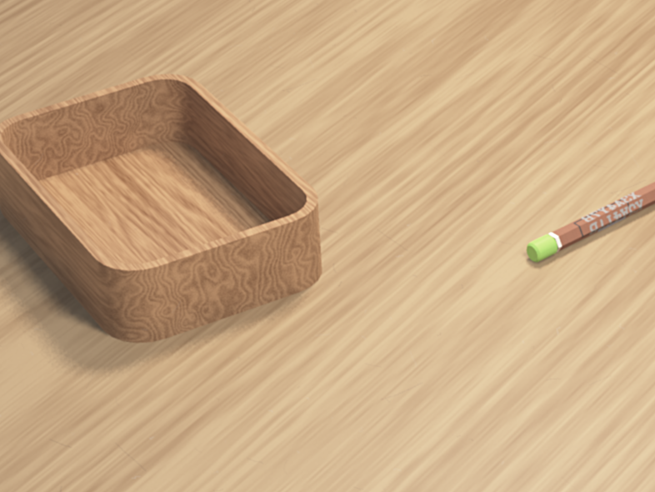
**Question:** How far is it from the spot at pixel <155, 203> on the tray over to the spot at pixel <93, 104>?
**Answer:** around 0.065 m

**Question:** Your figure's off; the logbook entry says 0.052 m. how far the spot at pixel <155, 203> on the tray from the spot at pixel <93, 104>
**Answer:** 0.052 m

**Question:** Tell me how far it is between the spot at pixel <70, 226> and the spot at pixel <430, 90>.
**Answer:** around 0.212 m

